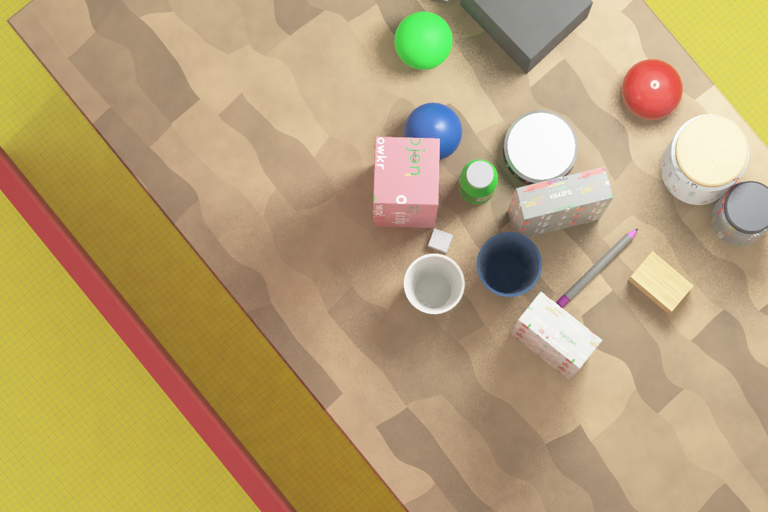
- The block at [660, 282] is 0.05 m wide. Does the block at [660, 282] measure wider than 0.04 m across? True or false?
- true
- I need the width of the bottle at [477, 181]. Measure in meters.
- 0.05 m wide.
